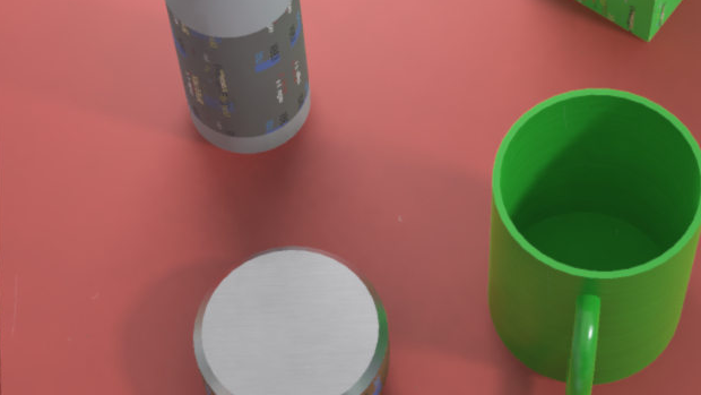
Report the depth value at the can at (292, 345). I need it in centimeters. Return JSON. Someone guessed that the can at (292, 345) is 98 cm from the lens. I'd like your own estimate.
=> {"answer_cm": 88.6}
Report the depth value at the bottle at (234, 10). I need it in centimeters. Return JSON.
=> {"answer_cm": 86.8}
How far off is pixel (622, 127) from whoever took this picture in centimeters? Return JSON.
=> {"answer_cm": 87.3}
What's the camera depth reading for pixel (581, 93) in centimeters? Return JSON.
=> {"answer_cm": 85.4}
